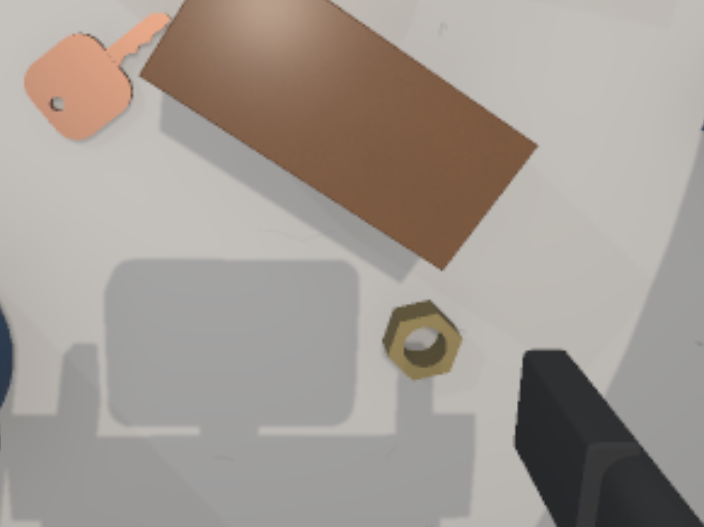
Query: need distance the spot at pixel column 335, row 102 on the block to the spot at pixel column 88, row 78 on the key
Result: 78 mm
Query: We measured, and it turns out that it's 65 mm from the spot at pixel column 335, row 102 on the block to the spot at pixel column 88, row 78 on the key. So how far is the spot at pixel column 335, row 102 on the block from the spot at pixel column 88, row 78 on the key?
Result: 65 mm
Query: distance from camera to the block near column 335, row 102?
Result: 134 mm
